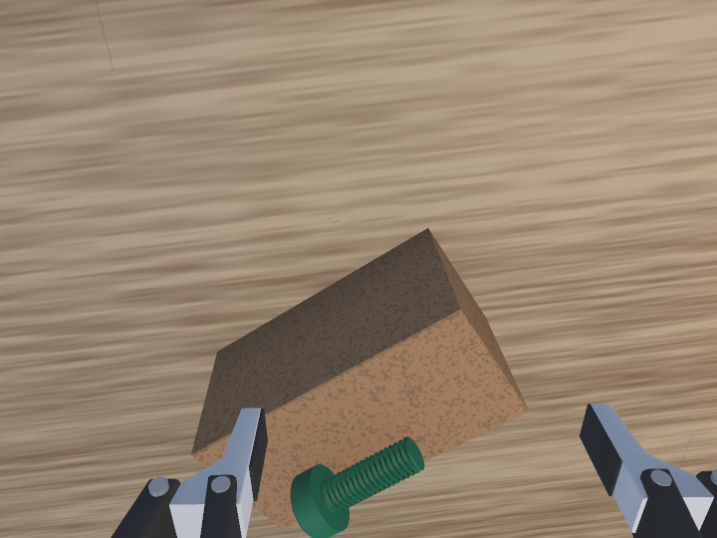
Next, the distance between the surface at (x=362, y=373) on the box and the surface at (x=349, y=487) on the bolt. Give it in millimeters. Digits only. 52
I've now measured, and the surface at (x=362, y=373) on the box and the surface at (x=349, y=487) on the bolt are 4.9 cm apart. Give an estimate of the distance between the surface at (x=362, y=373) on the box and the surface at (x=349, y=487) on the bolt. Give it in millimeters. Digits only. 49
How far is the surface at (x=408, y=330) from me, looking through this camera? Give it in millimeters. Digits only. 216
